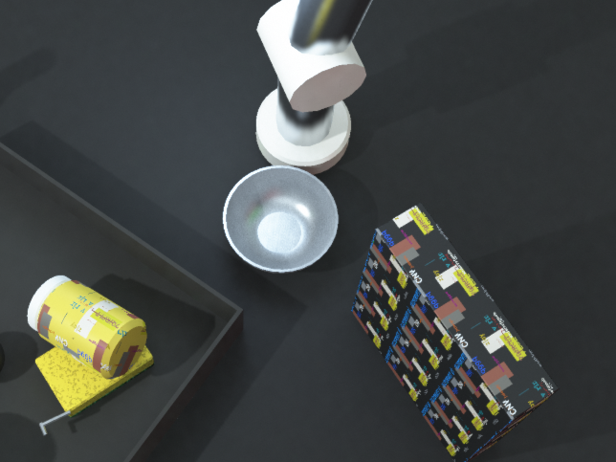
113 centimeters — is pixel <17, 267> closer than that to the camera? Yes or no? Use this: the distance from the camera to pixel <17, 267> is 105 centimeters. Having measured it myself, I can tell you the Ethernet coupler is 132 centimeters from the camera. Yes
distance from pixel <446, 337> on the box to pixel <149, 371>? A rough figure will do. Around 32 centimeters
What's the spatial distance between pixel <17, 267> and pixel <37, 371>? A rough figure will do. Around 11 centimeters
